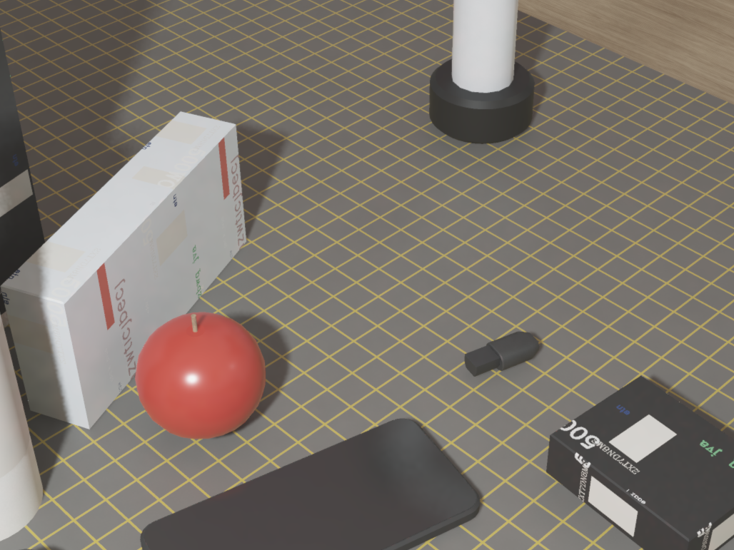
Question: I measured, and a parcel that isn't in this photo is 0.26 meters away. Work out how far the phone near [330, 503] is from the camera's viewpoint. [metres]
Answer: 0.661 metres.

